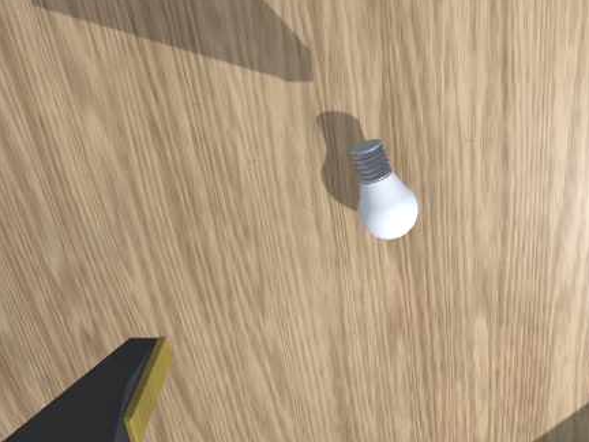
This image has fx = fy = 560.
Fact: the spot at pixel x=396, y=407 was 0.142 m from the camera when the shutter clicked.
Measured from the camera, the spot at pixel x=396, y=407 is 0.142 m away.
